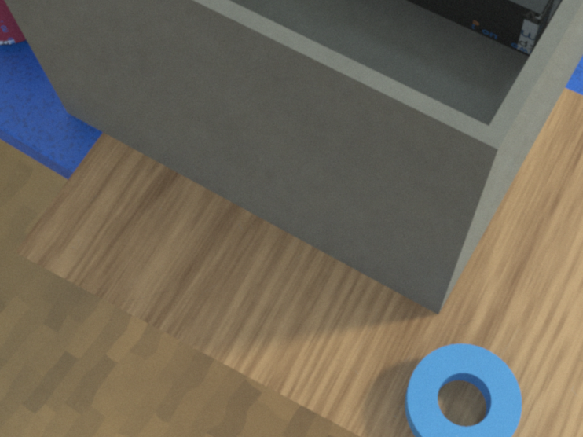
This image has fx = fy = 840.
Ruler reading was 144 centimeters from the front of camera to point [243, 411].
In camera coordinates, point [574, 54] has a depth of 51 centimeters.
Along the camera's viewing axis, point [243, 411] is 144 centimeters out.
